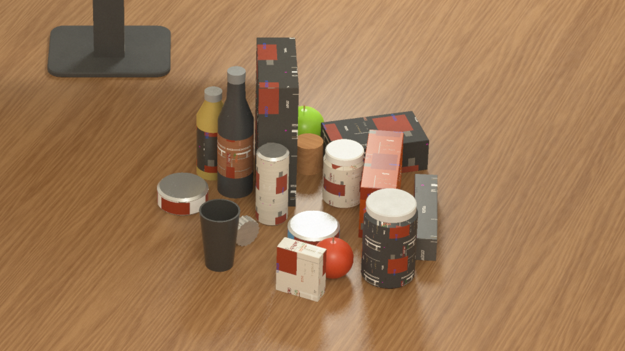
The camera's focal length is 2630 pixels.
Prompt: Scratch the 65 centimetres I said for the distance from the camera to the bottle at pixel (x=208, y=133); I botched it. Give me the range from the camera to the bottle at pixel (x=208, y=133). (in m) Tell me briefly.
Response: Relative to the camera, the bottle at pixel (x=208, y=133) sits at a depth of 4.38 m.

